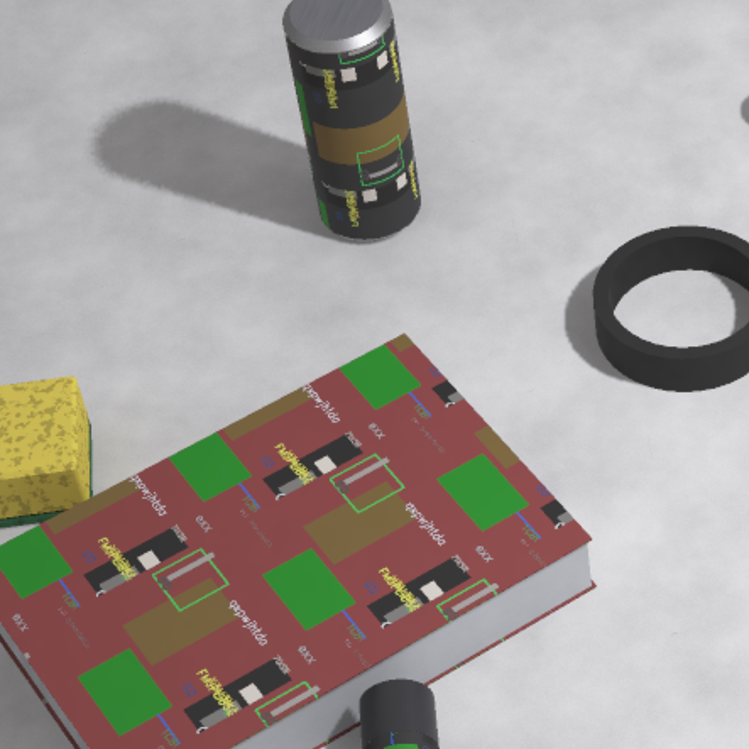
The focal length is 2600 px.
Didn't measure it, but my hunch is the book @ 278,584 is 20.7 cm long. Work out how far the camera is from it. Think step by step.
Real size ≈ 23.6 cm
Edges: (49, 710), (504, 444)
Apparent size = √((504 - 49)² + (710 - 444)²) = 527 px
Depth = focal length × real size / apparent size = 2600 × 23.6 / 527 = 116.4 cm
